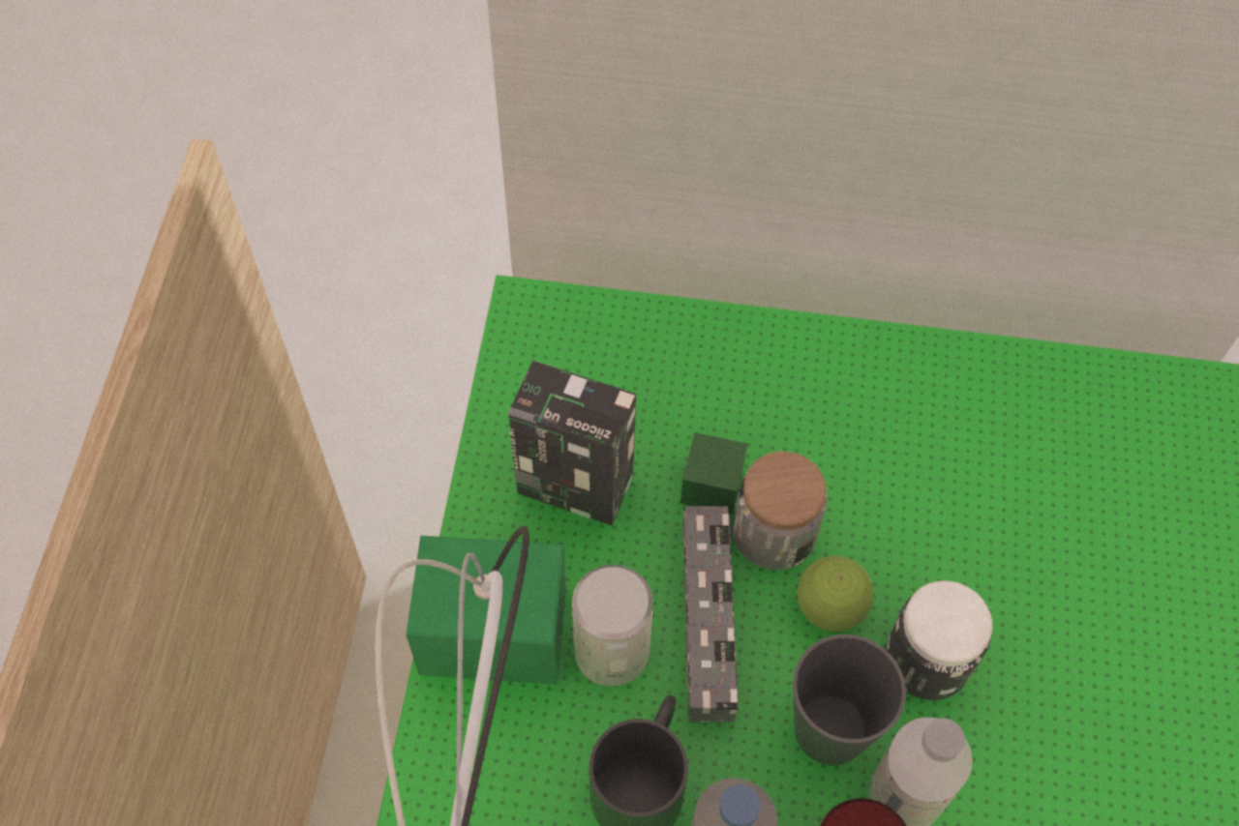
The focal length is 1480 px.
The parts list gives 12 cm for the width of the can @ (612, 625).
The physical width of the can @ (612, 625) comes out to 12 cm.
